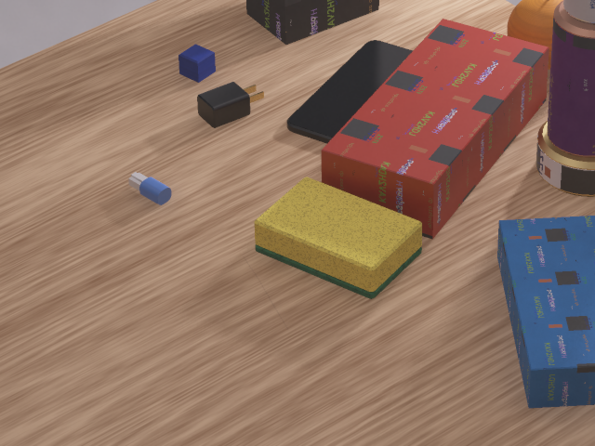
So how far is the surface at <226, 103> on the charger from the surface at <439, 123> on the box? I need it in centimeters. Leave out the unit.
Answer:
20
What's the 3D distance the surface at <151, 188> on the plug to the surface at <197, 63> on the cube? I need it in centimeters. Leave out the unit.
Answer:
18
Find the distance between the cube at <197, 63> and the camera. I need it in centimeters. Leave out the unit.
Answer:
201
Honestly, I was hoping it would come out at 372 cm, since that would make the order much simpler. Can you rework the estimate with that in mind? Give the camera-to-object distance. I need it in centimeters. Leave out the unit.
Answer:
201
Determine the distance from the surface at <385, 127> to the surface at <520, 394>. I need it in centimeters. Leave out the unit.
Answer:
29
